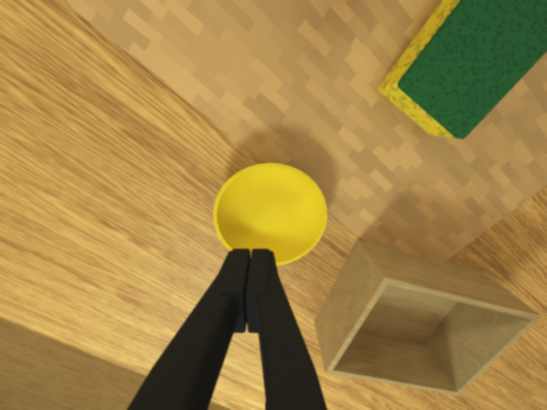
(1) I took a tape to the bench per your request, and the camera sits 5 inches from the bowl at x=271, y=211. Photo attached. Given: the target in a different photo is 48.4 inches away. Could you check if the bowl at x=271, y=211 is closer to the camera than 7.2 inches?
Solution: yes
